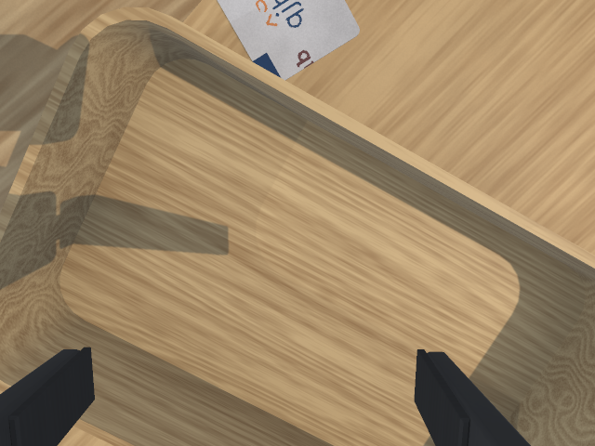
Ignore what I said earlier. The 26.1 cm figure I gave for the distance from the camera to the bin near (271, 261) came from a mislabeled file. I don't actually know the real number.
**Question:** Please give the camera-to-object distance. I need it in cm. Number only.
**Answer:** 22.7

